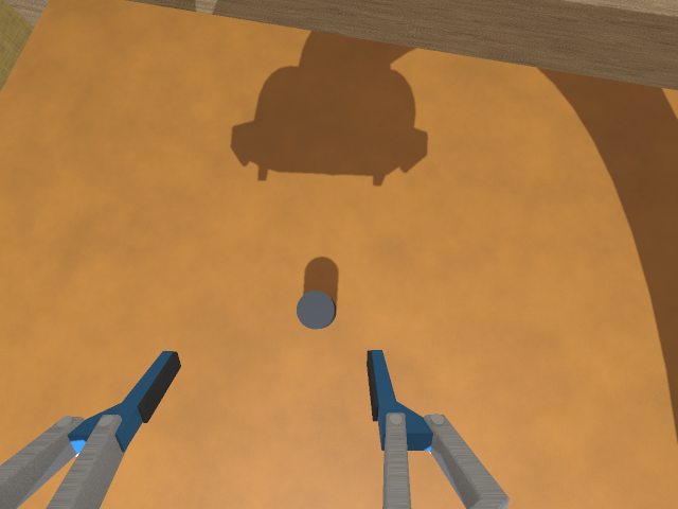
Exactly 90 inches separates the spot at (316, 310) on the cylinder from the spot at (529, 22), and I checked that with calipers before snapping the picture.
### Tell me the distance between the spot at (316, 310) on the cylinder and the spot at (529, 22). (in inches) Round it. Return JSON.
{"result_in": 90}

